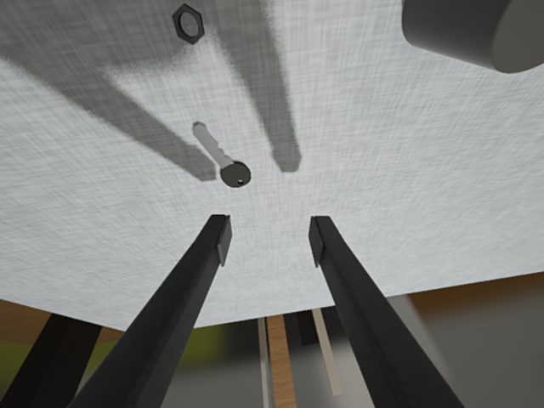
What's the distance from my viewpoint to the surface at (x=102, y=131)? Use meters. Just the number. 0.097
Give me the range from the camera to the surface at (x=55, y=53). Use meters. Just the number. 0.074
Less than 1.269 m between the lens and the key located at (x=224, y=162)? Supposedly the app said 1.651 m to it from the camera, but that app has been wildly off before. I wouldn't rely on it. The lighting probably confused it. yes
